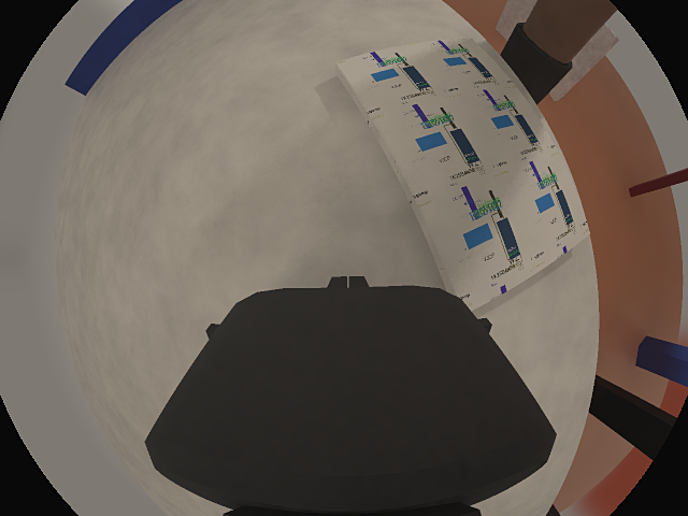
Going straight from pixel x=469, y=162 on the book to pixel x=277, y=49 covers 225 mm.
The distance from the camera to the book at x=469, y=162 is 130 mm.
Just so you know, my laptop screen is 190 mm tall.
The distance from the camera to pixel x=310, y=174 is 159 mm.
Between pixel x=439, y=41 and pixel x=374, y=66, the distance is 78 mm.
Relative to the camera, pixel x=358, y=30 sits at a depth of 158 mm.
